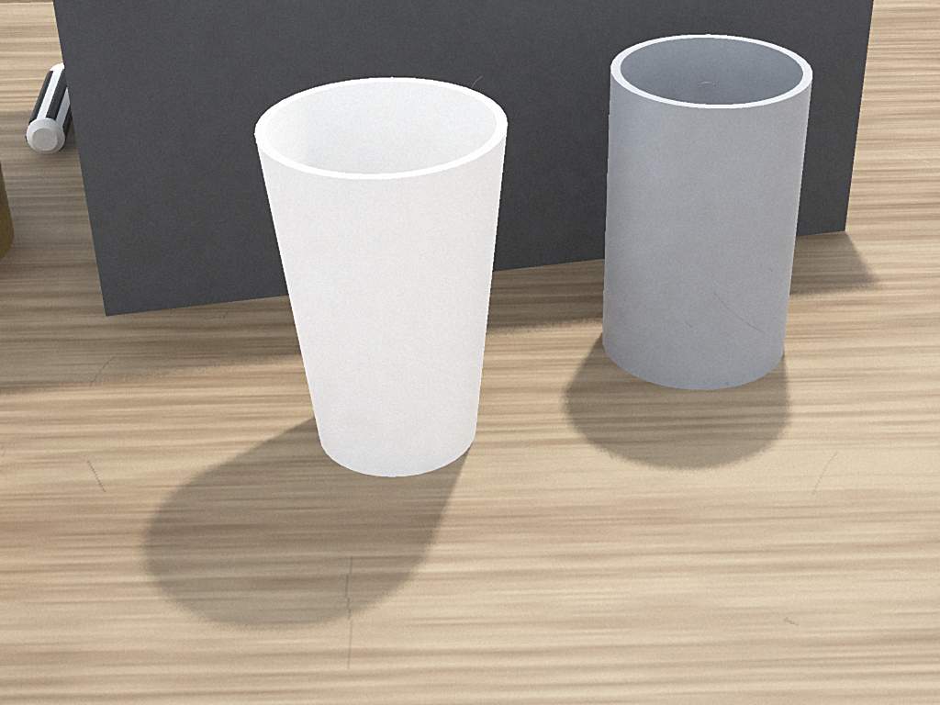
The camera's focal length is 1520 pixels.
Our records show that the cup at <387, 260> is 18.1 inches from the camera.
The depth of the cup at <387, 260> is 18.1 inches.
